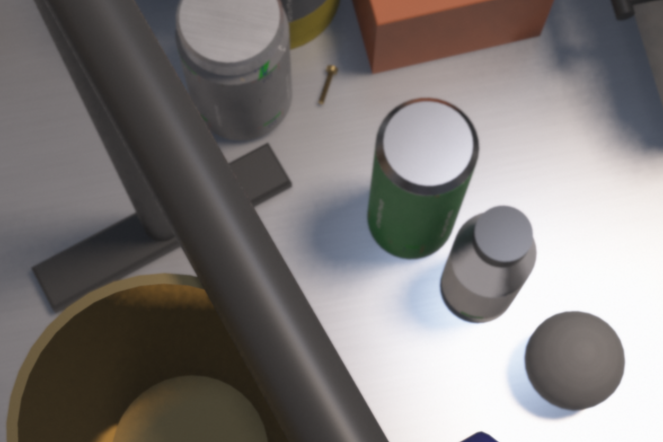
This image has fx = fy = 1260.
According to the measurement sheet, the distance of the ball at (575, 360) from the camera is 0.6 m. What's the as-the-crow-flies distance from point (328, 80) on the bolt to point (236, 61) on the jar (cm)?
10.9 centimetres
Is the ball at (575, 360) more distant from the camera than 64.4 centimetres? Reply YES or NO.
NO
